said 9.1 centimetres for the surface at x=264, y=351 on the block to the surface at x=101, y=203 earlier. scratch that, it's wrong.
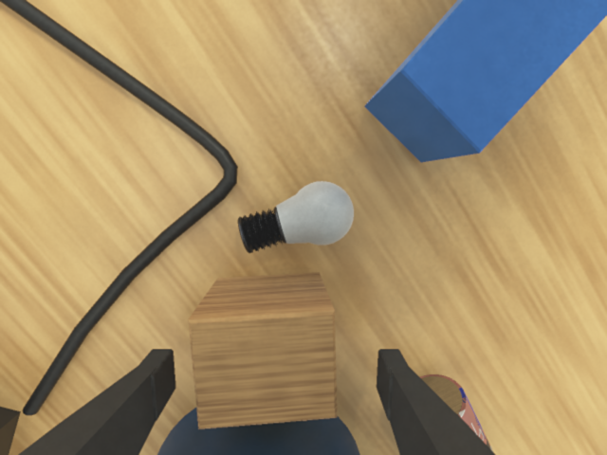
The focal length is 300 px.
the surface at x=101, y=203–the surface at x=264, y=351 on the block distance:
10.1 centimetres
